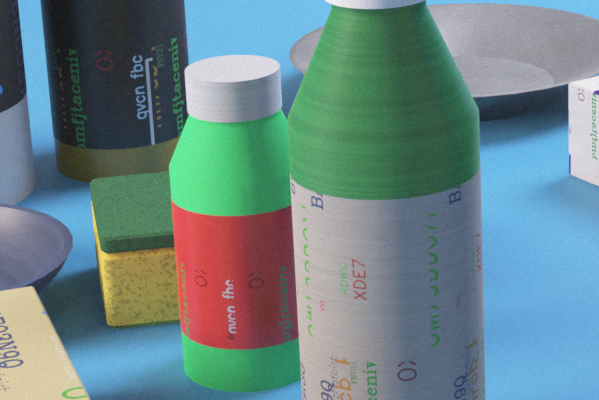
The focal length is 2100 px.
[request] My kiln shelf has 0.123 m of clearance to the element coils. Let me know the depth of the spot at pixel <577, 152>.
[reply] about 0.844 m
